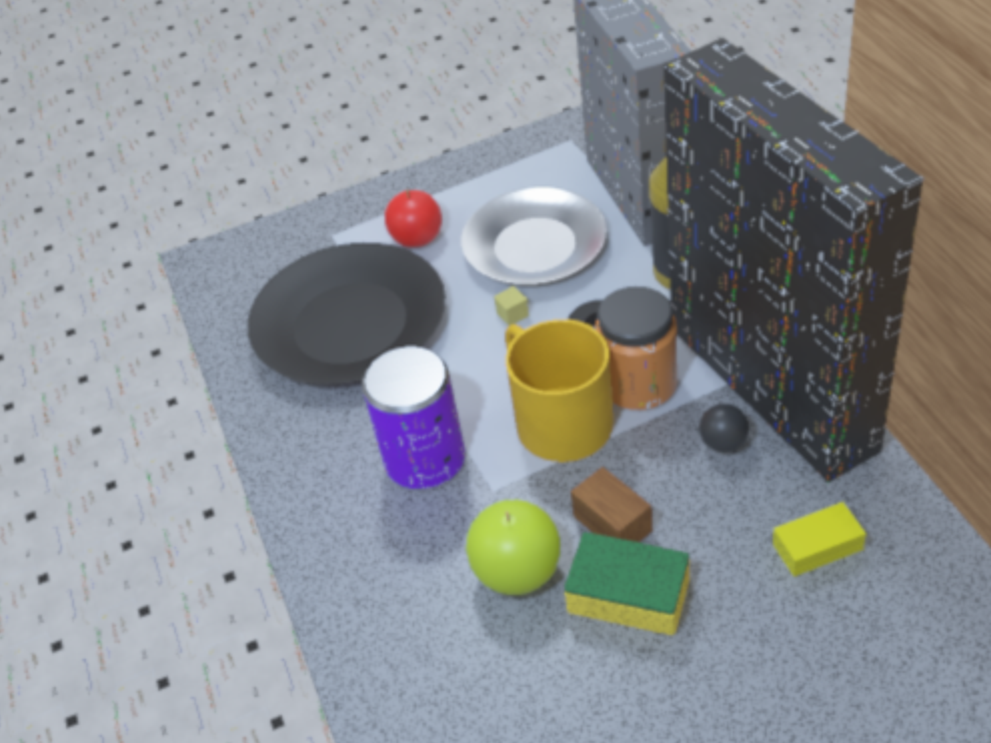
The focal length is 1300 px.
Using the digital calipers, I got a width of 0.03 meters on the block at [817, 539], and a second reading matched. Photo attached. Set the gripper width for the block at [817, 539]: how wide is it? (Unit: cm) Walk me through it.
Real span ≈ 3.0 cm (from the question)
So the width is 3.0 cm.
